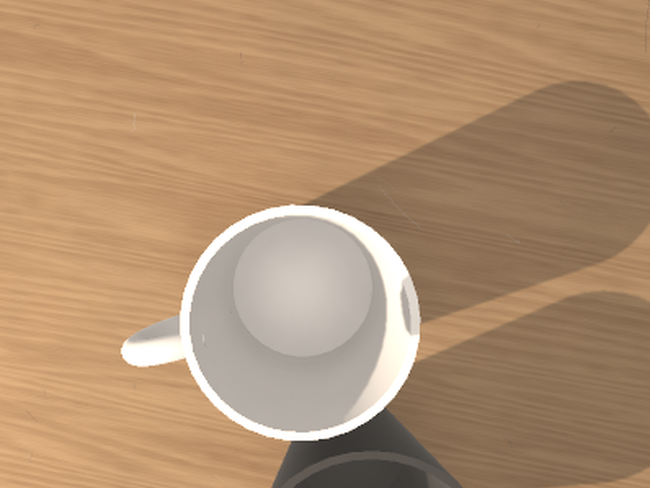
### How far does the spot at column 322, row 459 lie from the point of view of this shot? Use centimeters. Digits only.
17

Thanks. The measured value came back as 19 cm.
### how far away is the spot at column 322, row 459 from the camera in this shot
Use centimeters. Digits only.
19

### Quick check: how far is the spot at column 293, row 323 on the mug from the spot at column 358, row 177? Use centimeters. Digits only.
9.3

